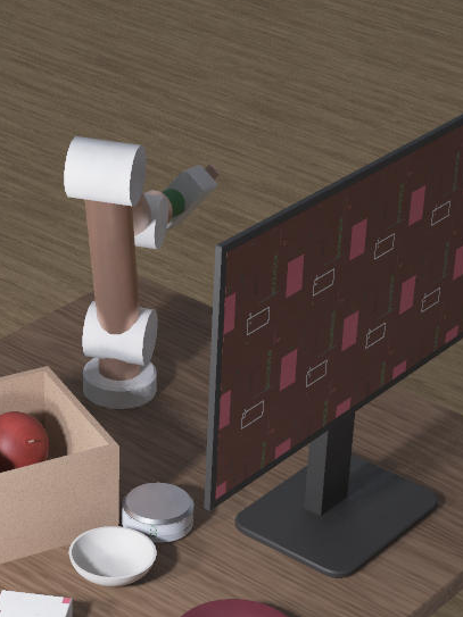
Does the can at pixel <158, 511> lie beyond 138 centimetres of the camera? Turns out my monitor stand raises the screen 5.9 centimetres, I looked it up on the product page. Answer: Yes
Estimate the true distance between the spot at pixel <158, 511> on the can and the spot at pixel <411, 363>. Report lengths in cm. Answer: 36
